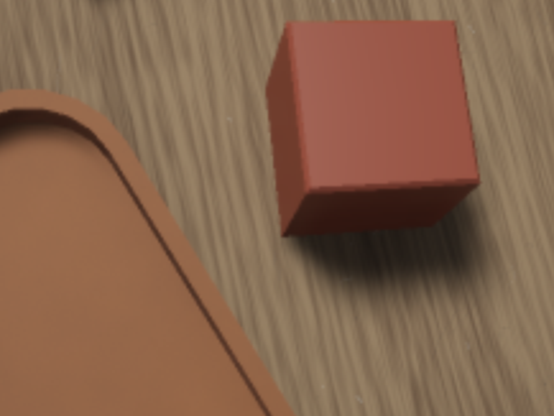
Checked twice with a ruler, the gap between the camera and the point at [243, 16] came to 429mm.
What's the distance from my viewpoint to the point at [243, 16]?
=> 429mm.
